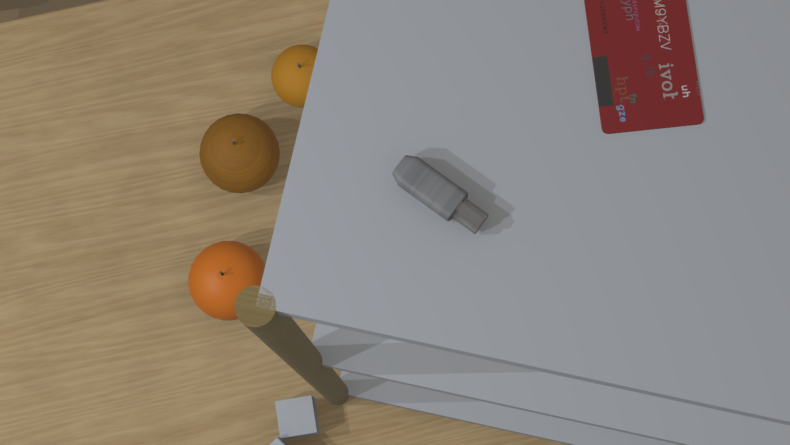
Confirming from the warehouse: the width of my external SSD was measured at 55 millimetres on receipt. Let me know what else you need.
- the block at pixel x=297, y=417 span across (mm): 36
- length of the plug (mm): 54
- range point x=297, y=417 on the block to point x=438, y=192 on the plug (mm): 561
